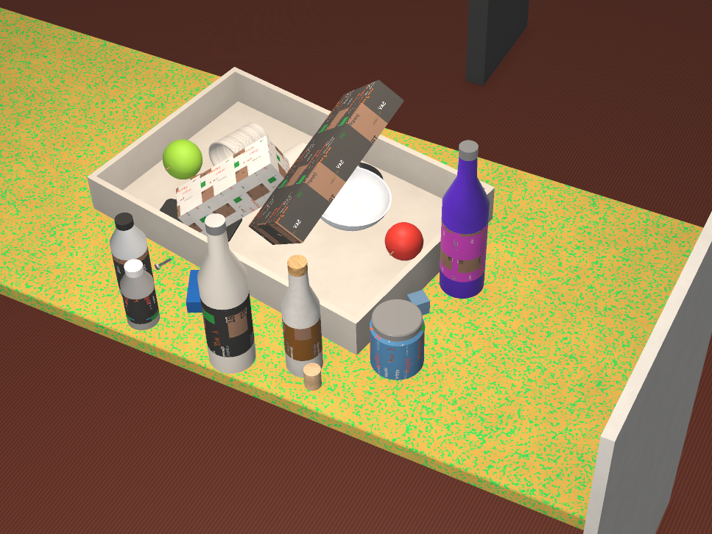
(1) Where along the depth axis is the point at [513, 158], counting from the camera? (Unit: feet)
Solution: That's 12.3 ft.
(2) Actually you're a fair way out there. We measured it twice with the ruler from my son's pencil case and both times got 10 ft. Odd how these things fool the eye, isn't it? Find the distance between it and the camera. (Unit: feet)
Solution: The camera is 10 ft from the point at [513, 158].
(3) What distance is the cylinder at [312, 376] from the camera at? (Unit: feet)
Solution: The camera is 5.6 ft from the cylinder at [312, 376].
